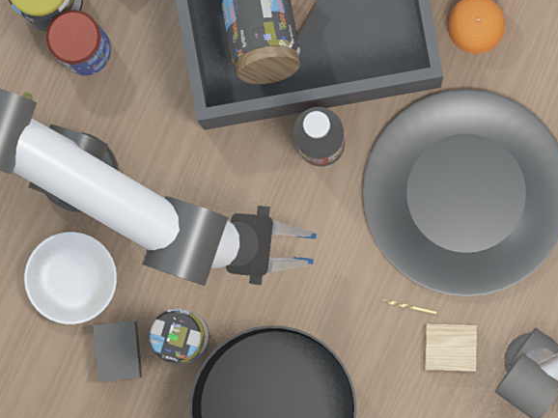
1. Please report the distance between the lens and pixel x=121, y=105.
About 9.9 feet.
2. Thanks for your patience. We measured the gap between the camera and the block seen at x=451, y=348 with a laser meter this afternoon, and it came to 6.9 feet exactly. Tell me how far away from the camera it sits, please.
Based on your figure, 6.9 feet.
